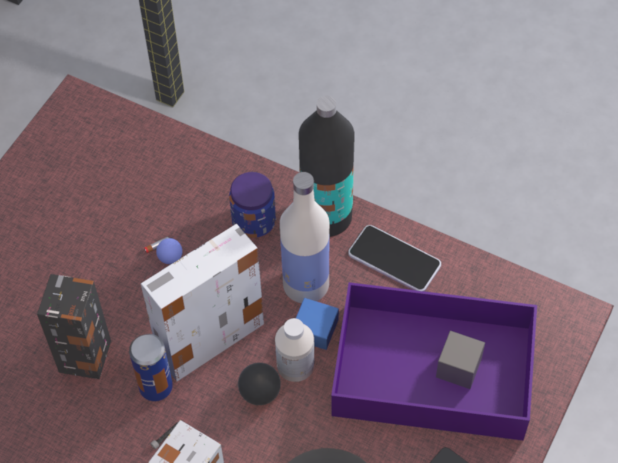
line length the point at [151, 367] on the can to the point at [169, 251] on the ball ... 27 centimetres
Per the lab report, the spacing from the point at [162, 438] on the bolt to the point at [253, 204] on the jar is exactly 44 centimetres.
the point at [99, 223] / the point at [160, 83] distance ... 142 centimetres
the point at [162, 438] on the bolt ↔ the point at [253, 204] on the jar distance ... 44 centimetres
